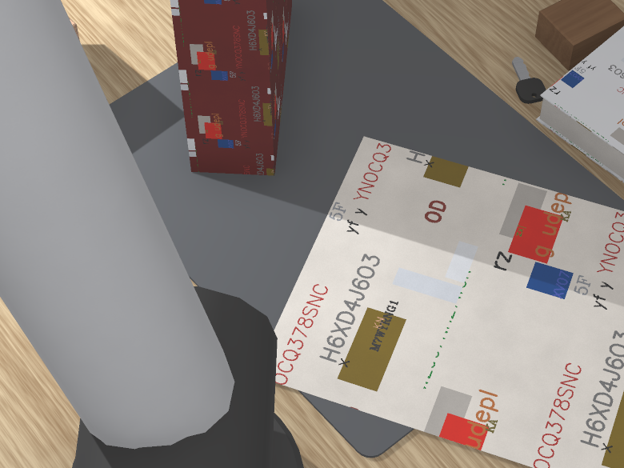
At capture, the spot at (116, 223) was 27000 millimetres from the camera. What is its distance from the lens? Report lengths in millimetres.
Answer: That 27000 millimetres doesn't fit this picture. I'd estimate 639 millimetres.
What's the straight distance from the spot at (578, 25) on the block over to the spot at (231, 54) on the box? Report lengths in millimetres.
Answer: 287 millimetres.
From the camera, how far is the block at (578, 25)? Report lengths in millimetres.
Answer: 1102 millimetres.
